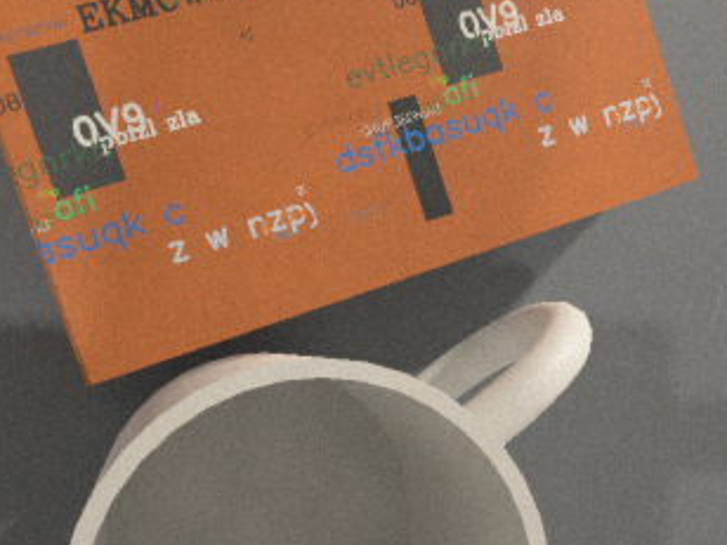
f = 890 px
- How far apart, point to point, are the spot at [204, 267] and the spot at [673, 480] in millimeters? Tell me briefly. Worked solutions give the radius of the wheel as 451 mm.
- About 139 mm.
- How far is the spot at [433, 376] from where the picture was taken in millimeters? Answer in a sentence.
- I'd estimate 199 mm.
